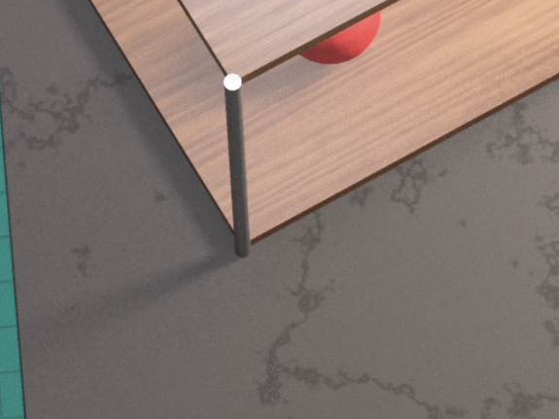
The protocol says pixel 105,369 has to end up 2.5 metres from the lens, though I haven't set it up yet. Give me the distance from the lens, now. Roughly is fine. about 2.9 metres
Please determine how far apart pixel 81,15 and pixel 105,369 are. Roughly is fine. about 0.3 metres
